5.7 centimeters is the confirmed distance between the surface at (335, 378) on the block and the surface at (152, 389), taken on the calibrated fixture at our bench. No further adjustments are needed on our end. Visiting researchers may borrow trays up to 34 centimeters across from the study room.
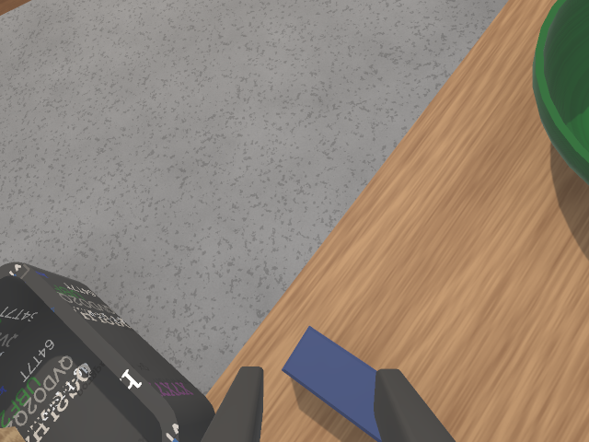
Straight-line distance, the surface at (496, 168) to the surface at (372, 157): 4.9 centimeters.
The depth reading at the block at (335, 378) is 12.5 centimeters.
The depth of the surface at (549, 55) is 14.7 centimeters.
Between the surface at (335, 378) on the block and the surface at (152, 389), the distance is 5.7 centimeters.
